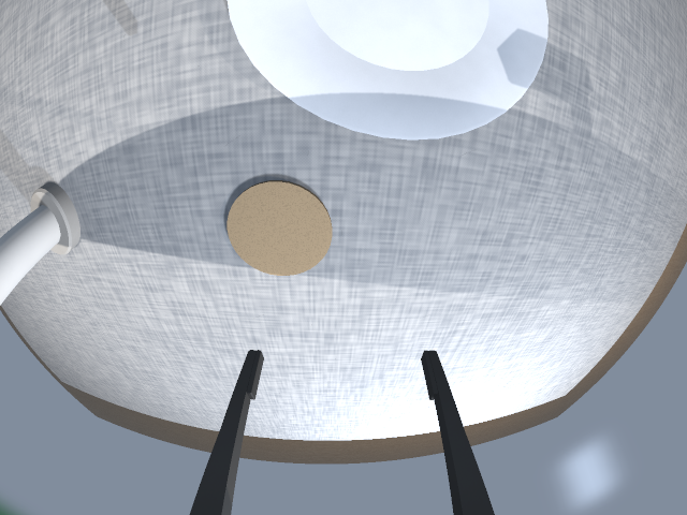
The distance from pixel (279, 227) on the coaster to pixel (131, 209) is 15 centimetres.
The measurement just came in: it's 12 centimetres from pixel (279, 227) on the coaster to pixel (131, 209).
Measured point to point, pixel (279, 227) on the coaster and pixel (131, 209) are 12 centimetres apart.
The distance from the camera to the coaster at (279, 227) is 17 centimetres.
